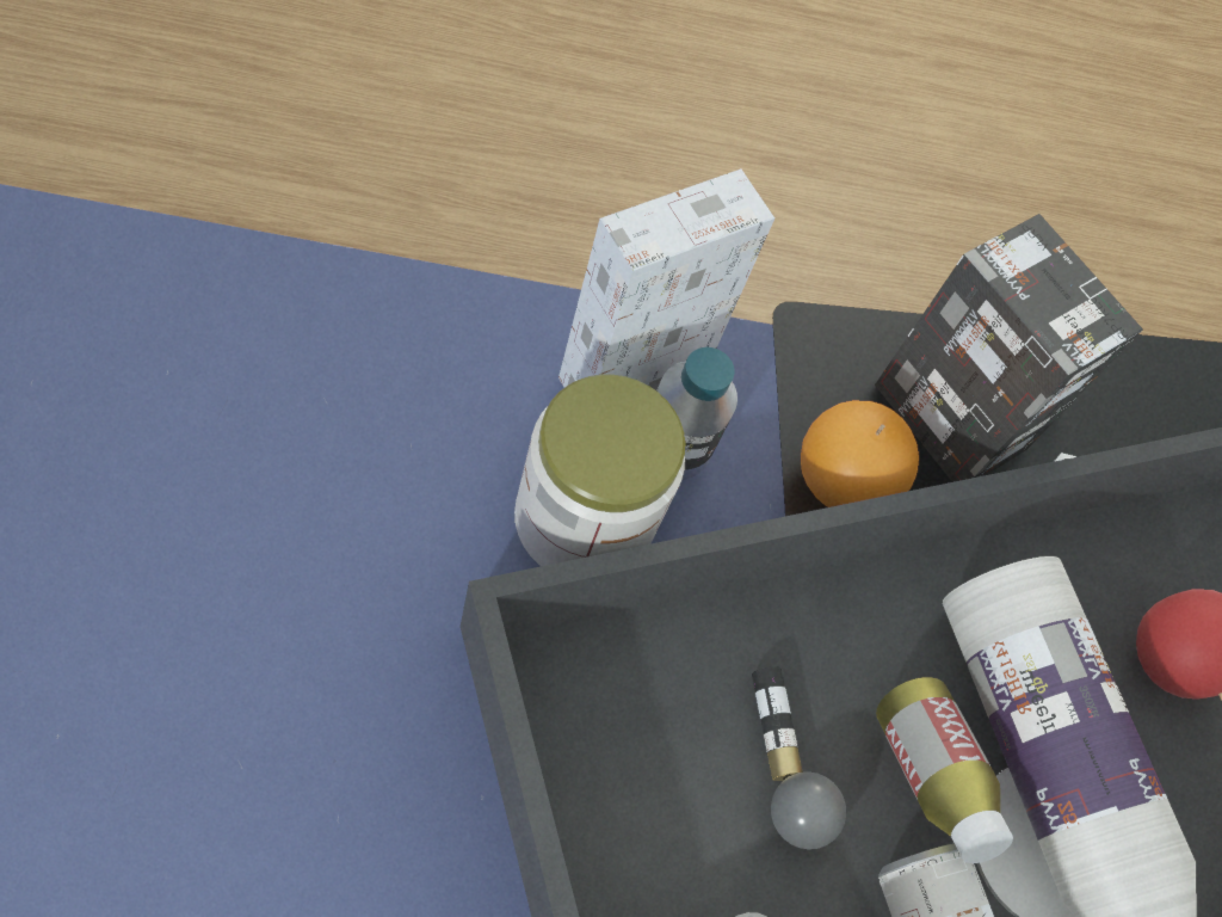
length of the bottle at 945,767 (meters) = 0.108
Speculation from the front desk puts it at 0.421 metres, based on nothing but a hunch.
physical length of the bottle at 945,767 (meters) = 0.108
